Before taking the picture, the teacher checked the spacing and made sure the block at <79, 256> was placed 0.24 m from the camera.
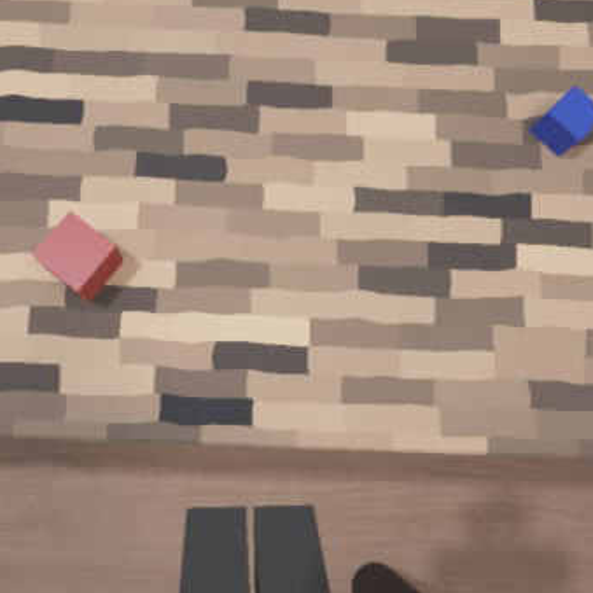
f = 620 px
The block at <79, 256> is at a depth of 0.24 m.
